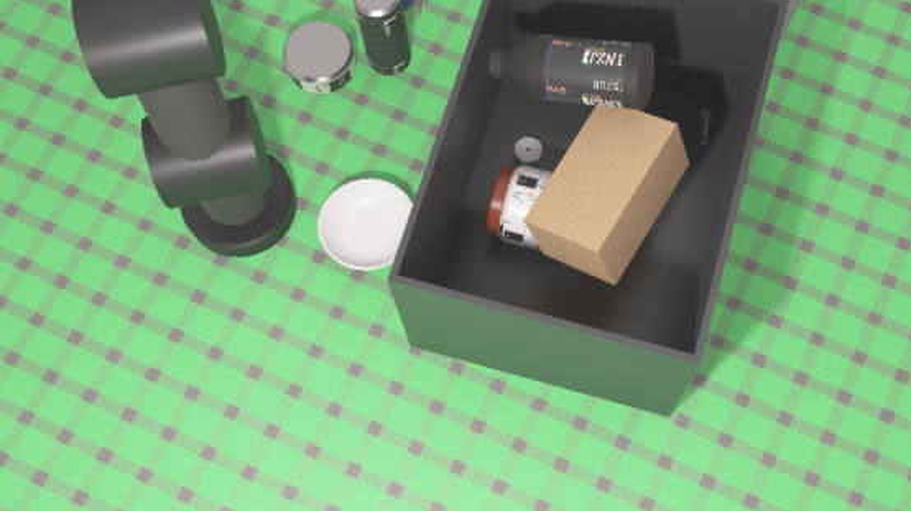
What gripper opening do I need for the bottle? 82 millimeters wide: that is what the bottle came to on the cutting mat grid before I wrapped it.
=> 82 millimeters
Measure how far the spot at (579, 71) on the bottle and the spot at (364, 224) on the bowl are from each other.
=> About 433 millimeters
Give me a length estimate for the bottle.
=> About 223 millimeters
